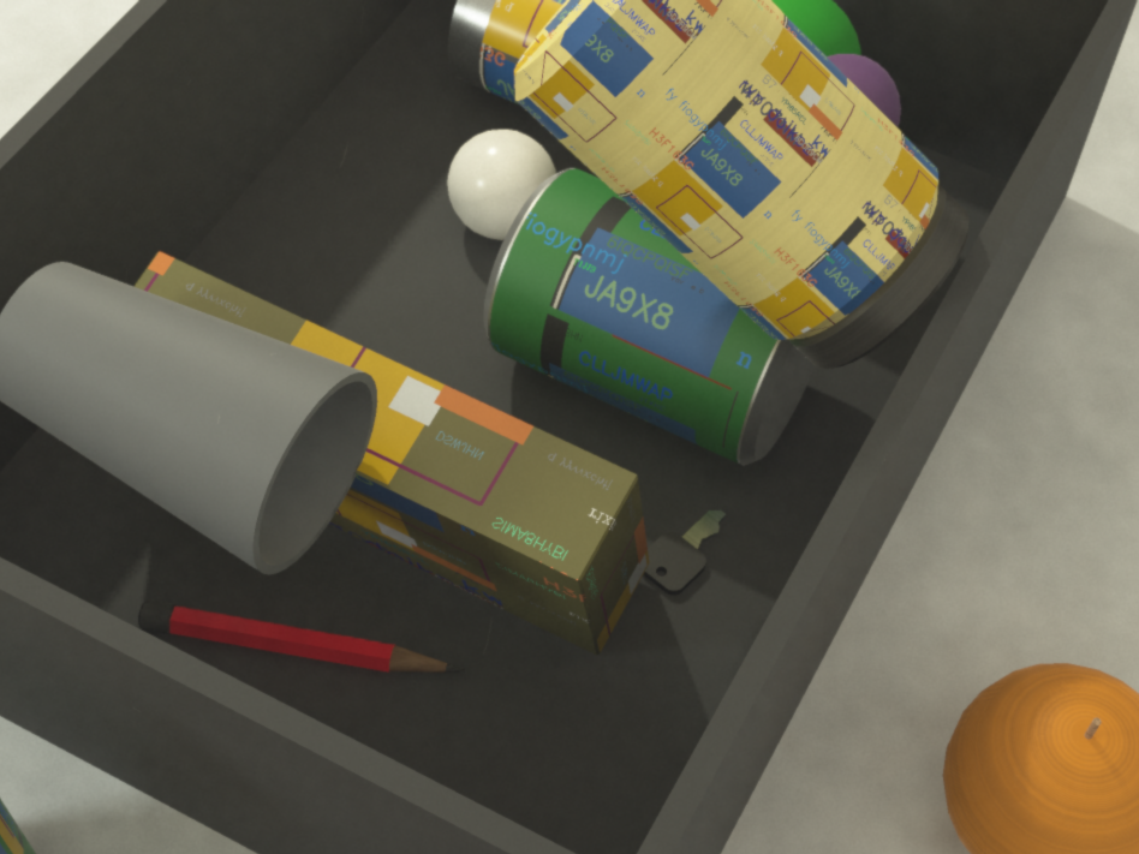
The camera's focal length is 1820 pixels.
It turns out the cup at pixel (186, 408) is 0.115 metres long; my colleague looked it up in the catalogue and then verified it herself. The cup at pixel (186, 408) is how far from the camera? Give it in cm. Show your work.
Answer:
Real span ≈ 11.5 cm (your figure)
Edges: (25, 282), (345, 493)
Span in the image = √((345 - 25)² + (493 - 282)²) = 383 px
Distance from the camera = focal length · real span / span in the image = 1820 · 11.5 / 383 = 54.6 cm
